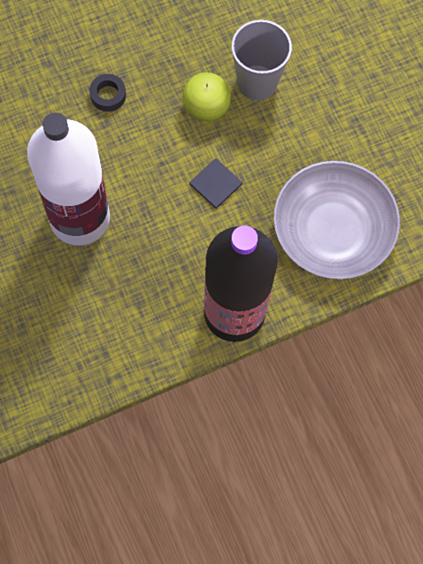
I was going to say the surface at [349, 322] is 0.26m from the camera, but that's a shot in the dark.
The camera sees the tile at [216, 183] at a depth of 1.63m.
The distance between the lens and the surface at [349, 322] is 2.42m.
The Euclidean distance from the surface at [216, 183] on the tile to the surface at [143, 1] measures 0.33m.
